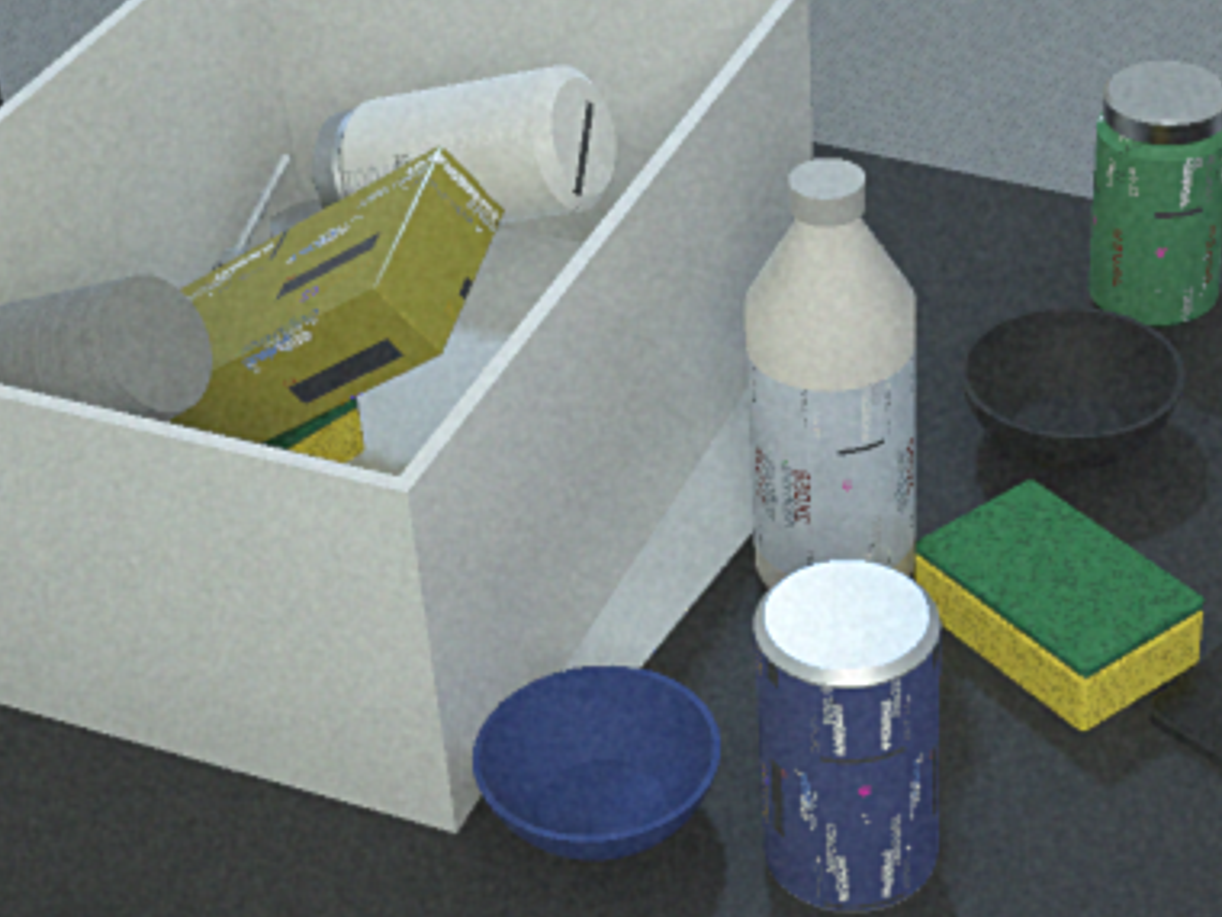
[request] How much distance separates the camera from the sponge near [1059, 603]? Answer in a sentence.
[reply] It's roughly 1.056 meters from the lens.
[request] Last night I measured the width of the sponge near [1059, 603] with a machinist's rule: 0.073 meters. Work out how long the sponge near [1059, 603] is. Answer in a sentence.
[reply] It's 0.109 meters long.
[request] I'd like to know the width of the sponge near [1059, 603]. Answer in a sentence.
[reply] I'll go with the given 0.073 meters.
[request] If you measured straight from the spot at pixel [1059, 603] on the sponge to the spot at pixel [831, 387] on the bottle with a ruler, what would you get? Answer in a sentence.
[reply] I get 0.127 meters.
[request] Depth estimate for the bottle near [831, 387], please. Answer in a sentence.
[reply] That's 1.039 meters.
